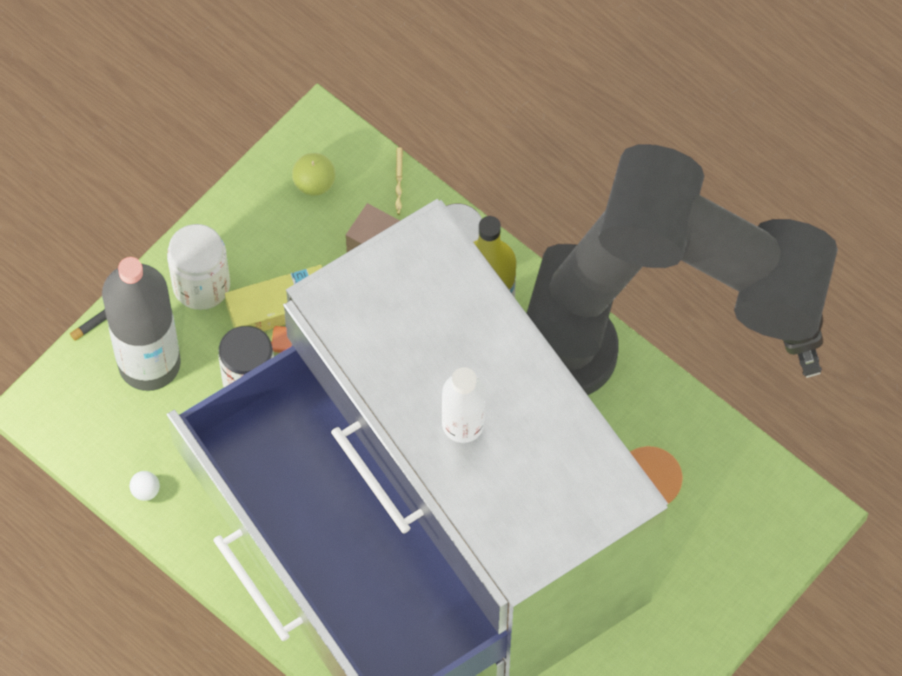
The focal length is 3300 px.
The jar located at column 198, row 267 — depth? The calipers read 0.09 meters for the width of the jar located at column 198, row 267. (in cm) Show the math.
Physical size = 9.0 cm (your figure)
Edges: (170, 271), (227, 262)
Apparent size = √((227 - 170)² + (271 - 262)²) = 58 px
Depth = focal length · physical size / apparent size = 3300 · 9.0 / 58 = 512.1 cm
